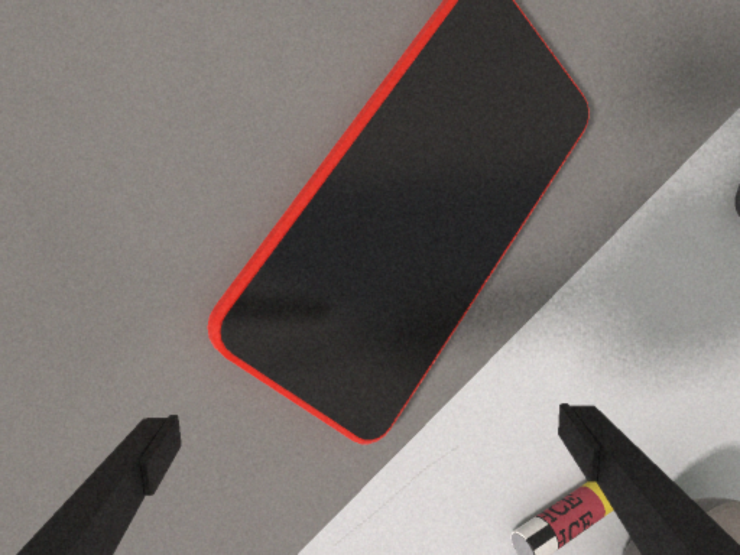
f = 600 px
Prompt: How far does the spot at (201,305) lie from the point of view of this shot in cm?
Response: 17

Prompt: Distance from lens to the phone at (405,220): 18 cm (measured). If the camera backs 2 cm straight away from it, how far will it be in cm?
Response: 20

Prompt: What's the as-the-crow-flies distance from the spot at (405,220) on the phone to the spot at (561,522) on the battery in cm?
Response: 13.3

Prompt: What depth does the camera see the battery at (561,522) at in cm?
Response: 22.5

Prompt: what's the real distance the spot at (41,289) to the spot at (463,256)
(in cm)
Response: 11.9

